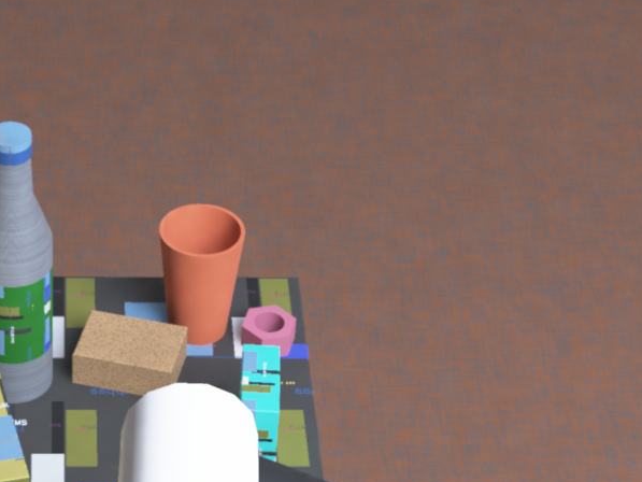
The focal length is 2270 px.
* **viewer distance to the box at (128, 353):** 1.73 m
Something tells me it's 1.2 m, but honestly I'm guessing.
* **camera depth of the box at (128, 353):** 1.73 m
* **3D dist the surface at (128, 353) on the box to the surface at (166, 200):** 1.23 m
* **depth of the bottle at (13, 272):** 1.64 m
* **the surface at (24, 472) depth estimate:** 1.58 m
